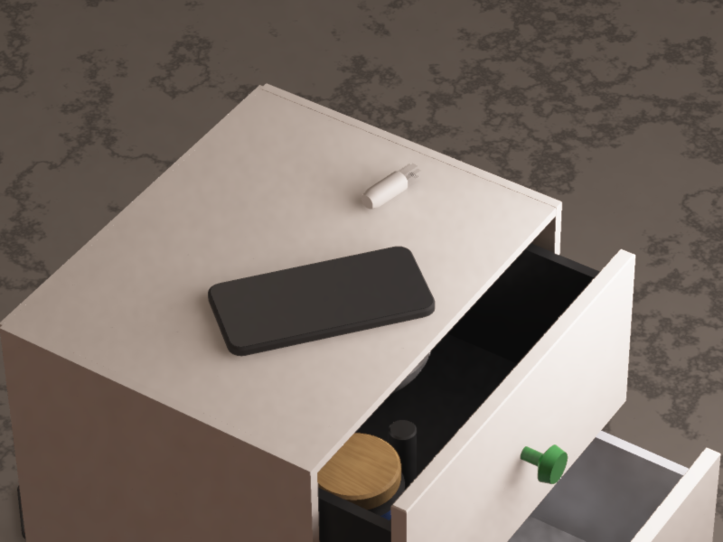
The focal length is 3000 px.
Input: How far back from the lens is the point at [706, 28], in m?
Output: 3.32
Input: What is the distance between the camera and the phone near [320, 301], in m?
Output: 2.05
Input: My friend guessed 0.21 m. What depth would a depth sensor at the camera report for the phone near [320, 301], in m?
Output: 2.05
